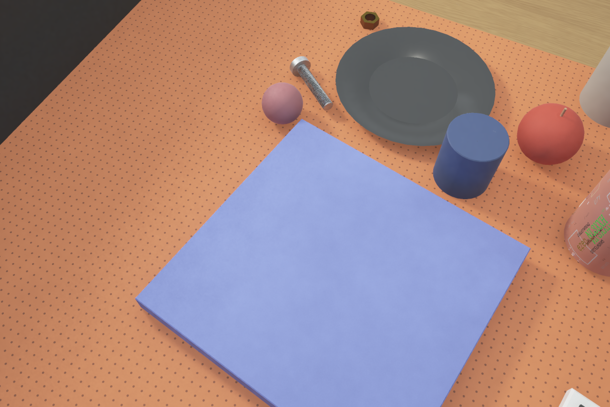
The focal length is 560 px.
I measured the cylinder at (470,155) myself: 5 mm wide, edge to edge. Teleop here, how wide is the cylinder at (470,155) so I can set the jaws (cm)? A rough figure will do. 5 mm can't be right. It looks like about 5 cm.
